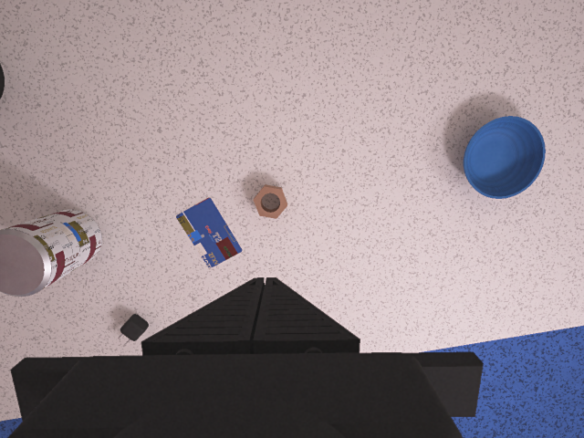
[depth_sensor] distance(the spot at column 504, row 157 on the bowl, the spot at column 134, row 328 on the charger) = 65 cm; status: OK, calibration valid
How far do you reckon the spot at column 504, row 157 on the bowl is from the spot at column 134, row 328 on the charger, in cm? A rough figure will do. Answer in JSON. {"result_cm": 65}
